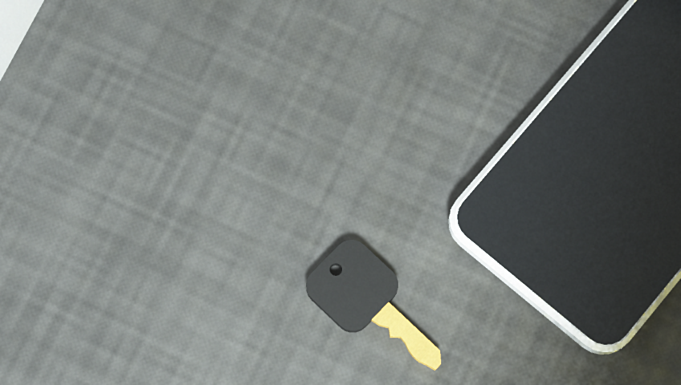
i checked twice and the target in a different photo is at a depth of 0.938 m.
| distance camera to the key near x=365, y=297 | 0.487 m |
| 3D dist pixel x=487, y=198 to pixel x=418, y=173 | 0.025 m |
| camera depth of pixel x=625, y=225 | 0.489 m |
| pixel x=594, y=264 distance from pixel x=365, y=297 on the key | 0.072 m |
